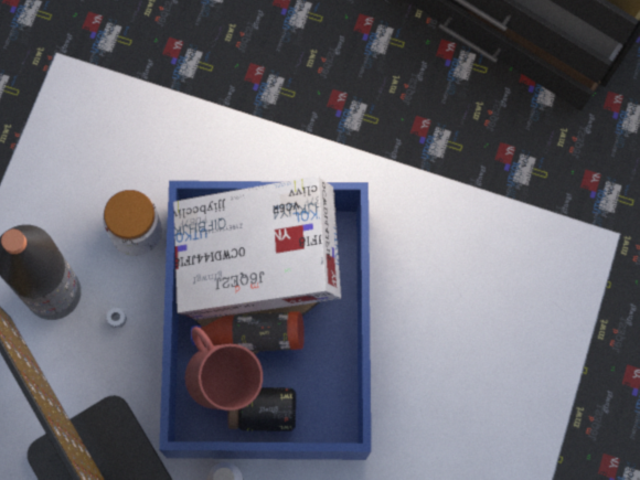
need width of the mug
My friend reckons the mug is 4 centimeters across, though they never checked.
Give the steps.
Depth ≈ 182.6 cm
Endpoints: (187, 365), (261, 376)
Size in pixels = √((261 - 187)² + (376 - 365)²) = 75 px
Focal length ≈ 1280 px
Physical size = depth · size in pixels / focal length = 182.6 · 75 / 1280 = 10.7 cm
